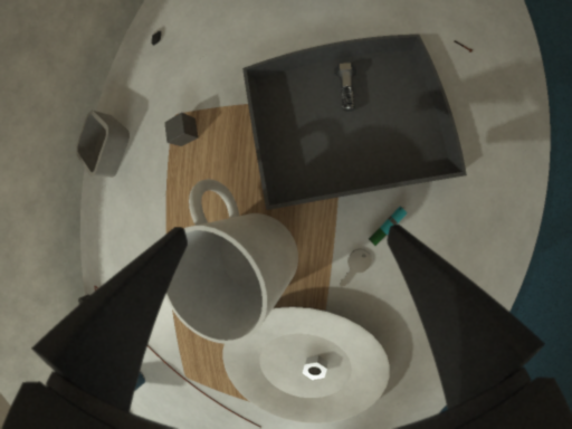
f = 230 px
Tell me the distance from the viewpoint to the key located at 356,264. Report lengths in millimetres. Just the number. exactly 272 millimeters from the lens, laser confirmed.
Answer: 272
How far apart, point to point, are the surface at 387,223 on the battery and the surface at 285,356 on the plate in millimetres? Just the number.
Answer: 249
